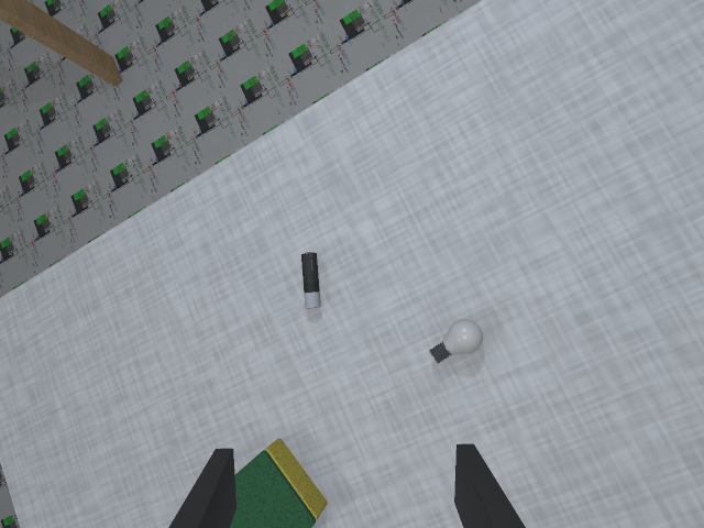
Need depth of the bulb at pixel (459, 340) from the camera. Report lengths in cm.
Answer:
approximately 33.5 cm
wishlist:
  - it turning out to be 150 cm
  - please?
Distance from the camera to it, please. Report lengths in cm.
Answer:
approximately 33.5 cm
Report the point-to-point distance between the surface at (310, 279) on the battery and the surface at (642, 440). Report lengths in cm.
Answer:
approximately 29.1 cm
